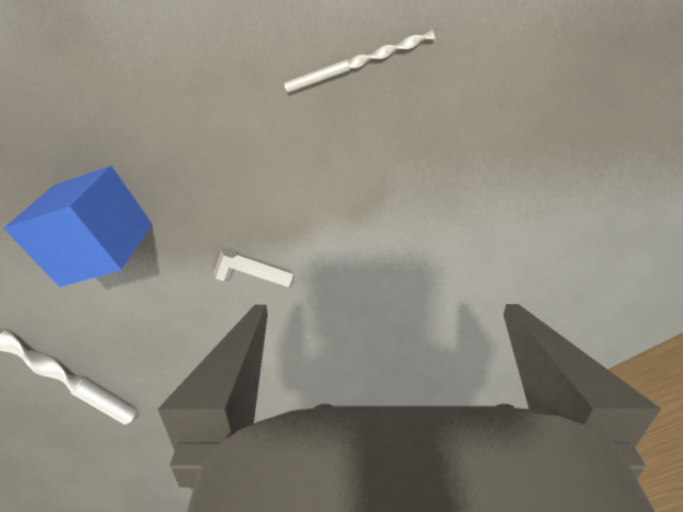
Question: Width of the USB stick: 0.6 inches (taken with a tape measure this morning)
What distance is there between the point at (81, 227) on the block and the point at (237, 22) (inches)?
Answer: 3.9

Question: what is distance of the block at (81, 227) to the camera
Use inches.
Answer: 6.8

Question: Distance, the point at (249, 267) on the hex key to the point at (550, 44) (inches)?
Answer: 6.4

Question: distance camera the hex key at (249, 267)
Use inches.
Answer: 8.7

